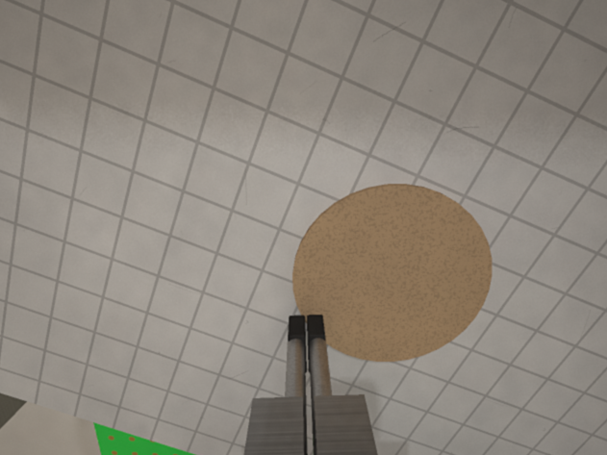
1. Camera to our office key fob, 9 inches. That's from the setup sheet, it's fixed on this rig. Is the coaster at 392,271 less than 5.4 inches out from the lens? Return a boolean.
false
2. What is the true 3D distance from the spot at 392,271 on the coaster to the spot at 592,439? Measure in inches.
I'd say 6.9 inches.
